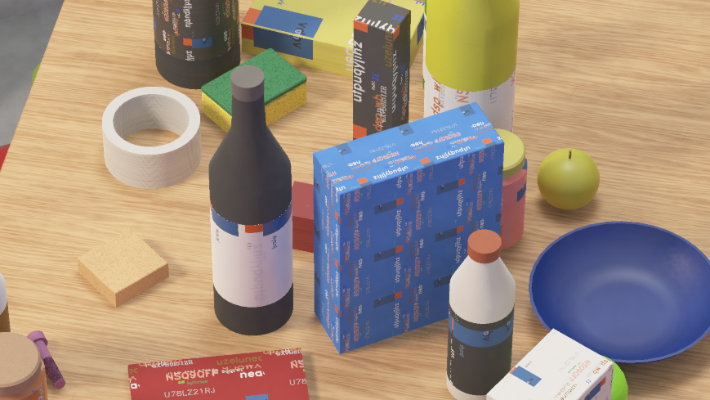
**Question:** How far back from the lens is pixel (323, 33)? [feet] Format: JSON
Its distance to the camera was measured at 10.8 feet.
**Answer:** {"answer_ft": 10.8}

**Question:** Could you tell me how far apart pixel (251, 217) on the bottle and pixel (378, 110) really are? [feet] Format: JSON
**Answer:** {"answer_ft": 0.9}

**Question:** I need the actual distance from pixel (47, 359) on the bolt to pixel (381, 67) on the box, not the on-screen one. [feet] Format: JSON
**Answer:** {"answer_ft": 1.4}

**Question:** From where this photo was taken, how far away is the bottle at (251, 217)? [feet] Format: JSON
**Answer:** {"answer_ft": 9.6}

